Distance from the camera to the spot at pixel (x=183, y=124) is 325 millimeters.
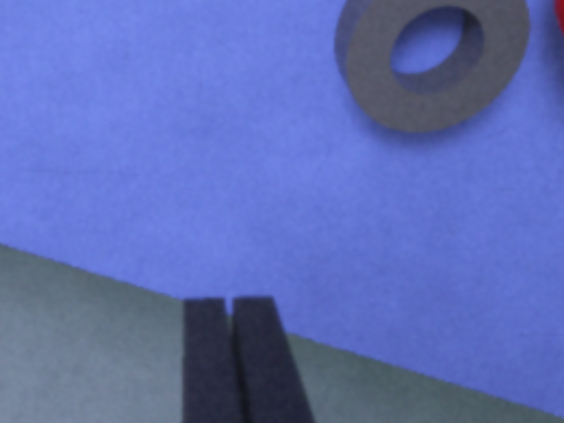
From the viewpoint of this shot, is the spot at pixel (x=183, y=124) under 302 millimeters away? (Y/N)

N

